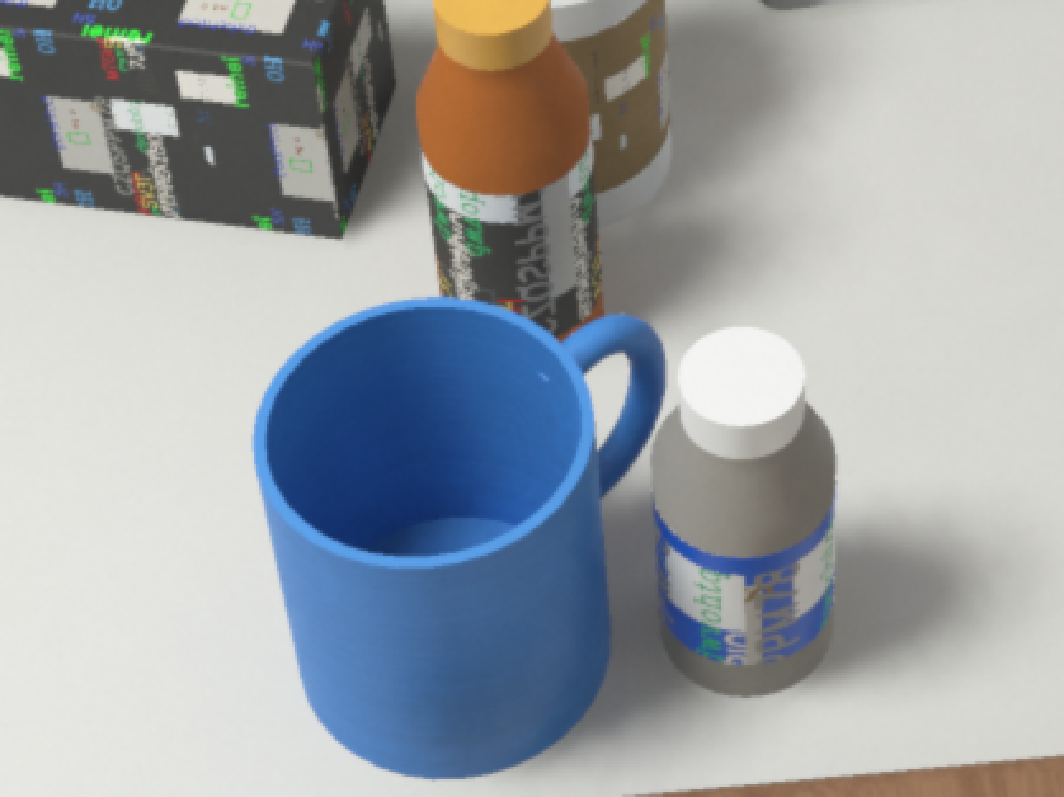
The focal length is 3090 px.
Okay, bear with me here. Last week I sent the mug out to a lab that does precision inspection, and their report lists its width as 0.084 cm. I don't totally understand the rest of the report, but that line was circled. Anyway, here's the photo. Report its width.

It looks closer to 0.084 m, so I'd double-check that 0.084 cm.

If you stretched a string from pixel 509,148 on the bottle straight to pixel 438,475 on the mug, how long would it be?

Close to 0.09 m.

